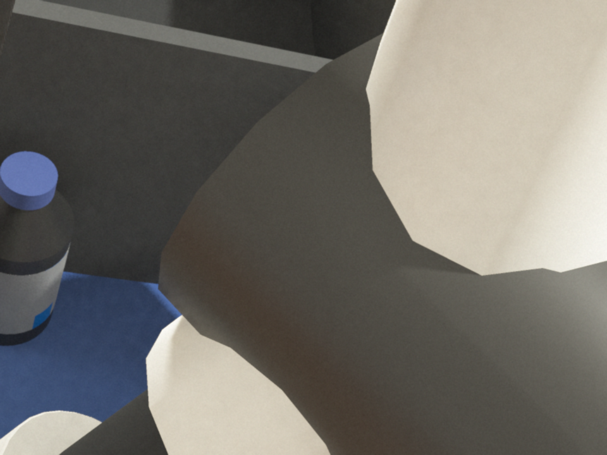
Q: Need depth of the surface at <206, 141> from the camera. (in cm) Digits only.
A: 59.1
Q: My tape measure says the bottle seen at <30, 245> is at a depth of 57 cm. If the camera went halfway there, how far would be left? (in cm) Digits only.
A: 28.5
